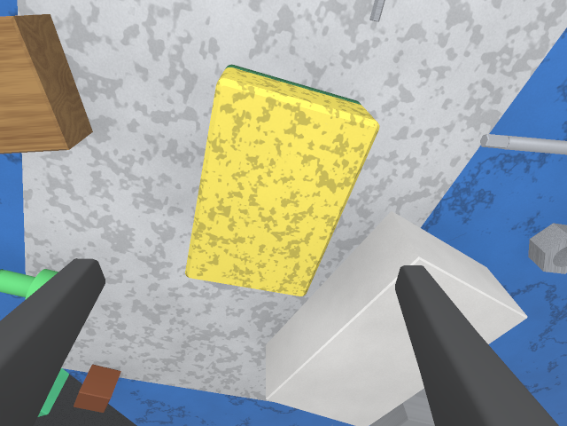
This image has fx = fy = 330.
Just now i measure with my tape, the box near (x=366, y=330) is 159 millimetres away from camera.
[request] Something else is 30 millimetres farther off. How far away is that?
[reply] It works out to 189 millimetres.
